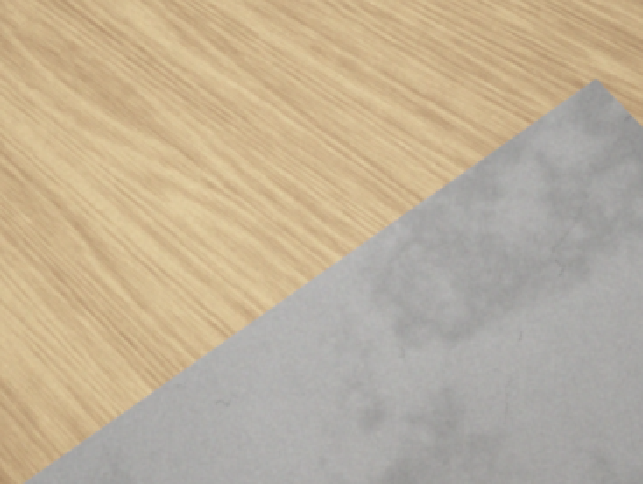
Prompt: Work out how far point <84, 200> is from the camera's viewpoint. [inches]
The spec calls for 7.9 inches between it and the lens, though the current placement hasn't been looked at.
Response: Roughly 9.2 inches.

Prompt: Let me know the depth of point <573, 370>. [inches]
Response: Around 6.9 inches.

